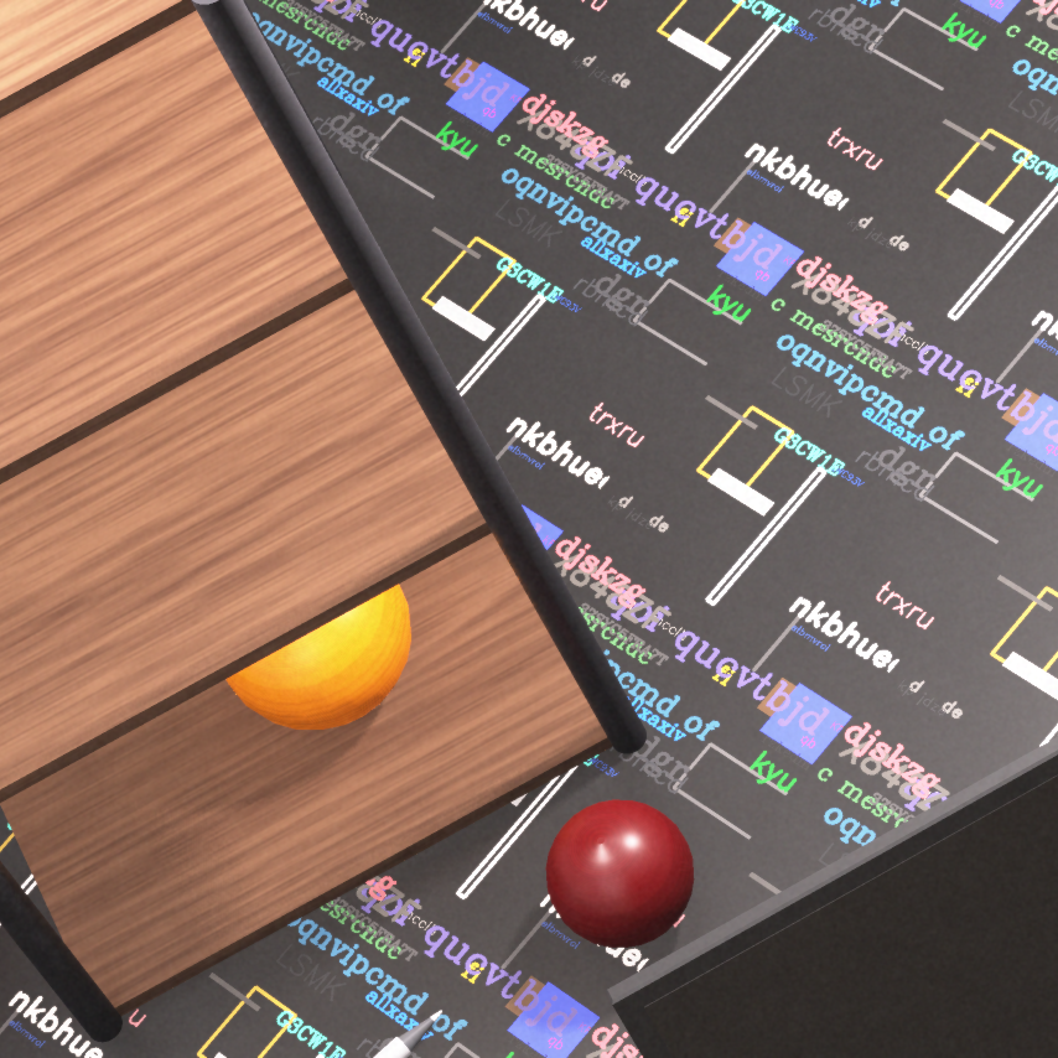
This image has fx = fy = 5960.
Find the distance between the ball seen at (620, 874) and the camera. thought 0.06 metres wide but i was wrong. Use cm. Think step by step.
True span ≈ 5.6 cm
Edges: (546, 874), (693, 874)
Span in pixels = 693 − 546 = 147 px
Distance = focal length × true span ÷ span in pixels = 5960 × 5.6 ÷ 147 = 227.0 cm
